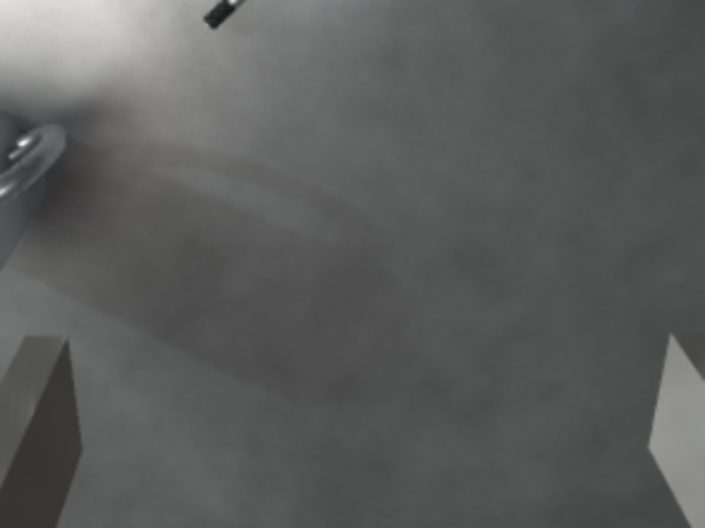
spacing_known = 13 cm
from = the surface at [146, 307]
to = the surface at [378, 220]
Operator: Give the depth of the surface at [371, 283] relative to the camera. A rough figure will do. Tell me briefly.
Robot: The depth of the surface at [371, 283] is 47 cm.
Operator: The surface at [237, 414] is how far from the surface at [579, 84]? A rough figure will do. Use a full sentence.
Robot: The distance from the surface at [579, 84] to the surface at [237, 414] is 25 cm.
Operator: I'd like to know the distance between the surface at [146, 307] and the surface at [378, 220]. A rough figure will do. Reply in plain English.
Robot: Straight-line distance, the surface at [146, 307] to the surface at [378, 220]: 13 cm.
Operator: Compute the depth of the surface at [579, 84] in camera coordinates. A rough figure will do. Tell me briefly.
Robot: The camera depth at the surface at [579, 84] is 42 cm.
